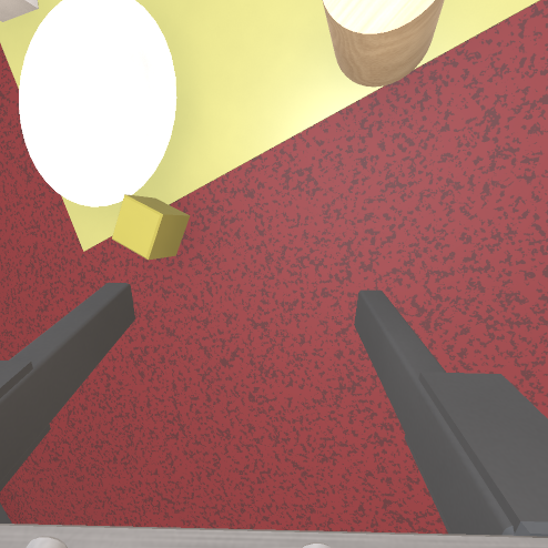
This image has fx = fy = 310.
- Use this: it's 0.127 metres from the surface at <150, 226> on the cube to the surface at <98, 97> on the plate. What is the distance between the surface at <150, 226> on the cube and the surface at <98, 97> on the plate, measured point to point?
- 0.127 metres
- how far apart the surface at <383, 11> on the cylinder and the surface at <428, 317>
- 0.162 metres
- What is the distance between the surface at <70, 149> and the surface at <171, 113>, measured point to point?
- 0.111 metres
